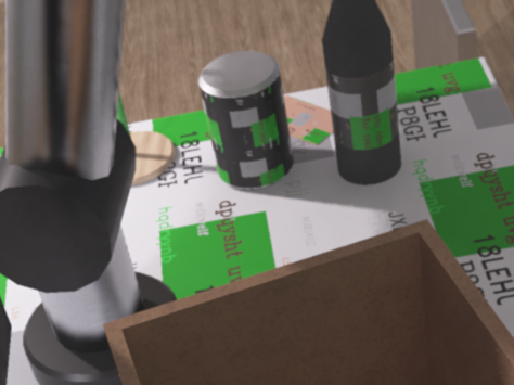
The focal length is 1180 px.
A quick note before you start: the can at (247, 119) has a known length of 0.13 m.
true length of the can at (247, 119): 0.13 m
